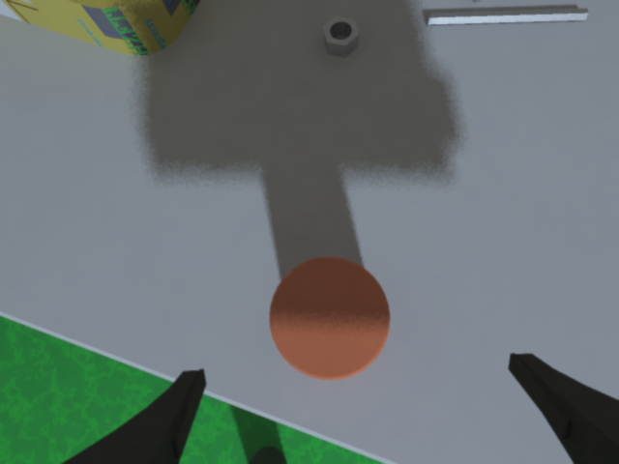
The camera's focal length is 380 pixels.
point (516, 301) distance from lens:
6 inches
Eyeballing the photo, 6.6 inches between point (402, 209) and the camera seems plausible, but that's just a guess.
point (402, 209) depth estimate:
6.5 inches
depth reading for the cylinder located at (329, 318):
4.3 inches
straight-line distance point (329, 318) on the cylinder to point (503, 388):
3.3 inches
